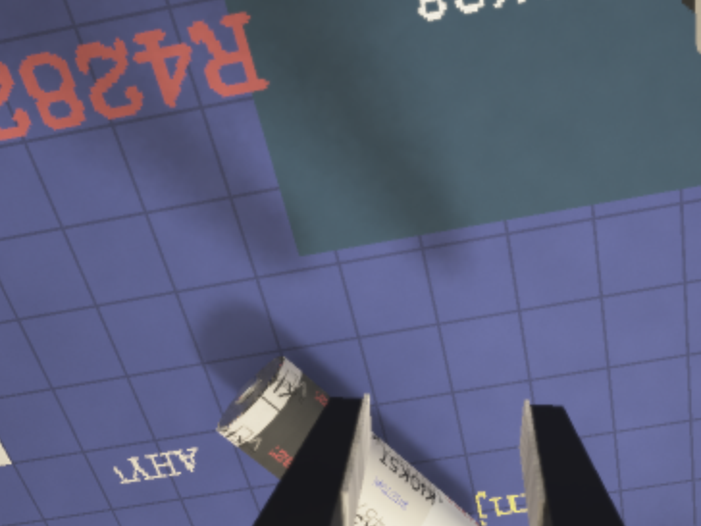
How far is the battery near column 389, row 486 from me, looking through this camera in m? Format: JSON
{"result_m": 0.143}
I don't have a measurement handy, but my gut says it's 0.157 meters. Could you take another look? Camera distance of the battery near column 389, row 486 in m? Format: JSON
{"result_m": 0.143}
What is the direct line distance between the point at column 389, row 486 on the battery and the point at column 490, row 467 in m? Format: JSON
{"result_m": 0.031}
